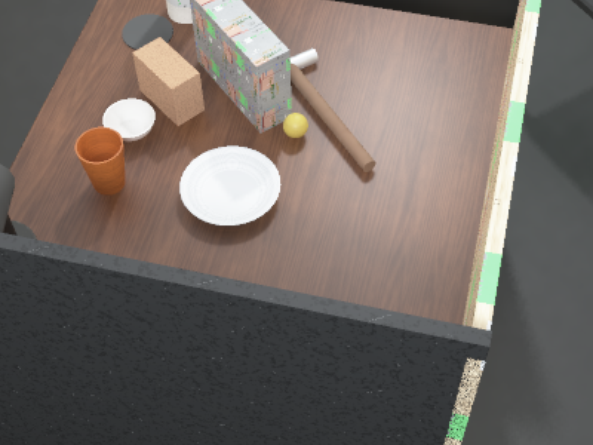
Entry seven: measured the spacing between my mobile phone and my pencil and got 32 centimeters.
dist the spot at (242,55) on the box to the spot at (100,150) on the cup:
28 centimeters
